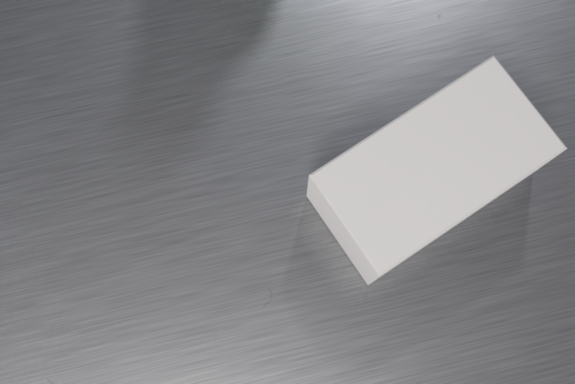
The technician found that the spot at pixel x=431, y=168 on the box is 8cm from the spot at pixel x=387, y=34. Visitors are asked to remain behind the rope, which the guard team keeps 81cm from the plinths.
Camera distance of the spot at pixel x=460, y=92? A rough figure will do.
Depth: 25cm.

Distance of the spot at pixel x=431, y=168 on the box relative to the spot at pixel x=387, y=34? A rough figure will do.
Using the given value, 8cm.

